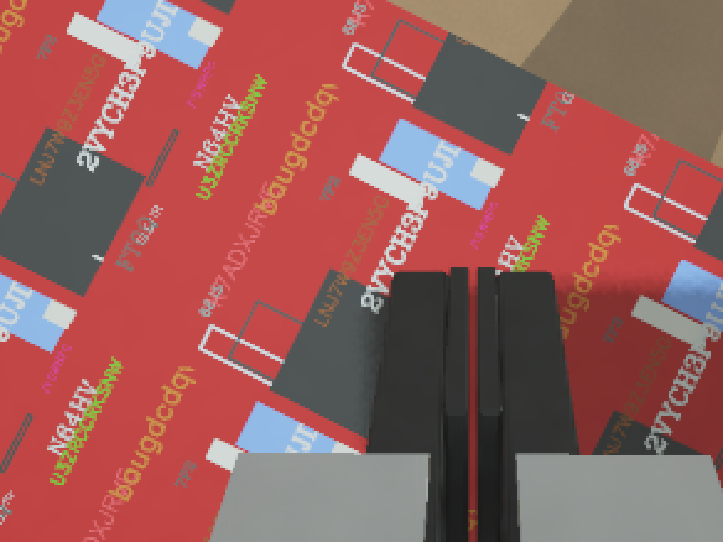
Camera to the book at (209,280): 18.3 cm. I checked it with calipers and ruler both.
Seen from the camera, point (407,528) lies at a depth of 8.4 cm.
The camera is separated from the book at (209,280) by 18.3 cm.
